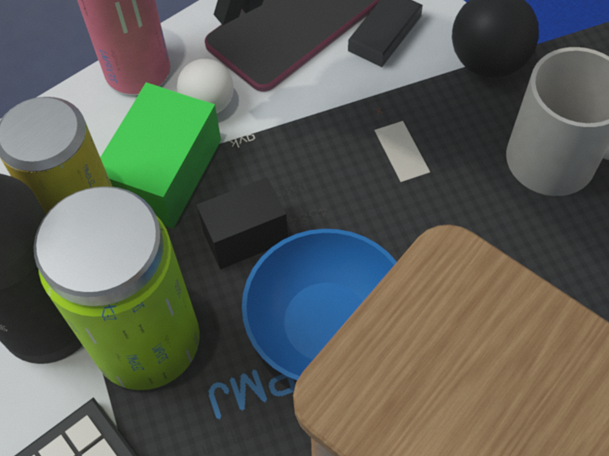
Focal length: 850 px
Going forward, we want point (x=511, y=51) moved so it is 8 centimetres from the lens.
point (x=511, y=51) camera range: 62 centimetres.
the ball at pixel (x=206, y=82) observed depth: 62 centimetres.
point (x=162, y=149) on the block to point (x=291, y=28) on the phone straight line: 17 centimetres.
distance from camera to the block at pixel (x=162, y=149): 59 centimetres.
